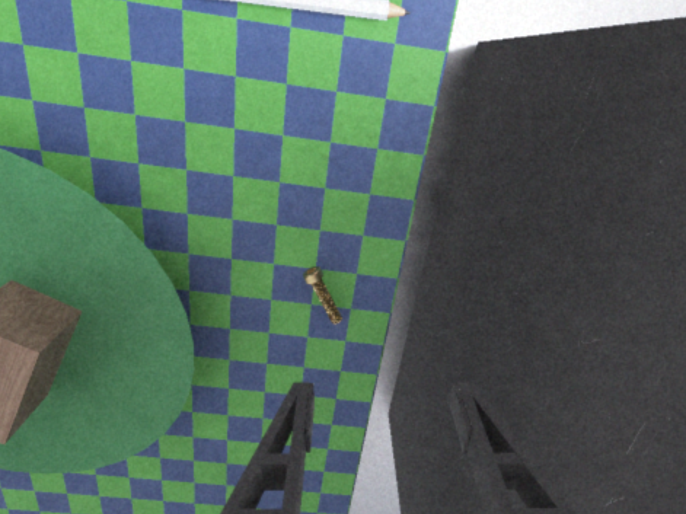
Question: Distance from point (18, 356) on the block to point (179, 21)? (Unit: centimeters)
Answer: 20.3

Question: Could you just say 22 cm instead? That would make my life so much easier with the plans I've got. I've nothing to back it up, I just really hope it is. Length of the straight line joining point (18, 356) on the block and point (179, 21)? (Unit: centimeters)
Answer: 20.3

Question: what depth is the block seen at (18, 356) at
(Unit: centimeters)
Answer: 24.3

